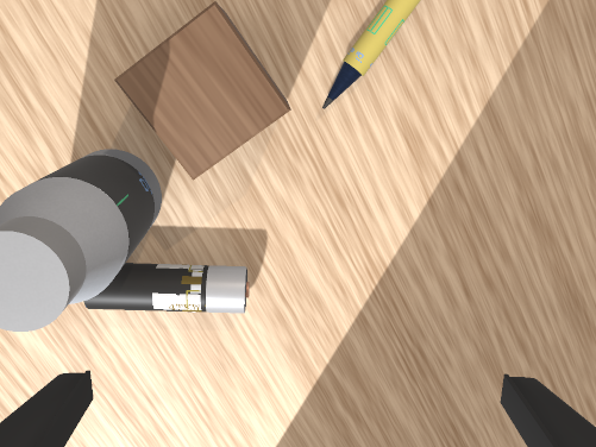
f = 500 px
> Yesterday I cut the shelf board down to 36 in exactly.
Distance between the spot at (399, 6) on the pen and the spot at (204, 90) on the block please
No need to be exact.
roughly 3 in
